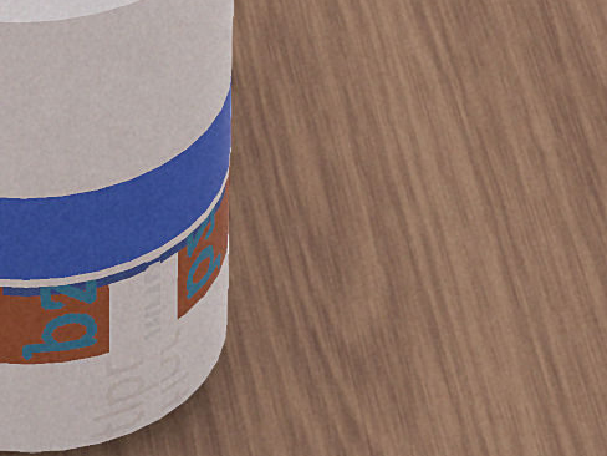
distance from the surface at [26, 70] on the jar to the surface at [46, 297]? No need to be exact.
Roughly 5 centimeters.
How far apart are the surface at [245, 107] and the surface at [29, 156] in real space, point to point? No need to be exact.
Roughly 14 centimeters.
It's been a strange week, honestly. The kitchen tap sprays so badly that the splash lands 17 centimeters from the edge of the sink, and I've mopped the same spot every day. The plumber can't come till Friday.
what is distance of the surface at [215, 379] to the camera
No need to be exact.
Roughly 68 centimeters.
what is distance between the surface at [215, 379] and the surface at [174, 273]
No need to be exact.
Roughly 4 centimeters.
